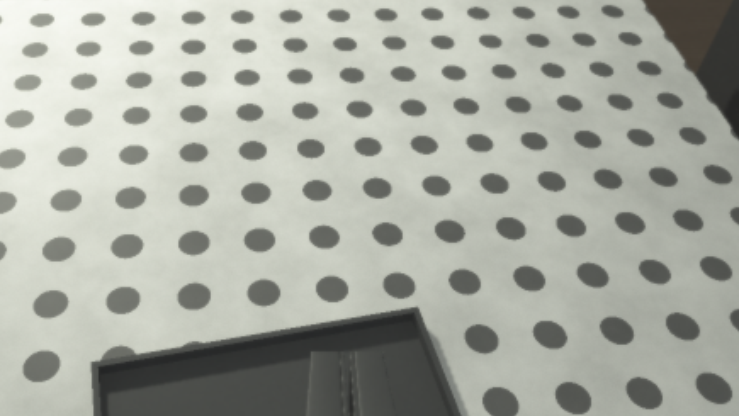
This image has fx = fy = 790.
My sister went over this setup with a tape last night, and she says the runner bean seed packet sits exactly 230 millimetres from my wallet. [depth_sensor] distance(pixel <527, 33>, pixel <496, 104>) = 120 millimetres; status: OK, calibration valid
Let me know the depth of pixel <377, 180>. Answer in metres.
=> 0.619 m
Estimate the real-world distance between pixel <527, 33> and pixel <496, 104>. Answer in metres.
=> 0.12 m
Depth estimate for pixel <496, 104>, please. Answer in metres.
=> 0.698 m
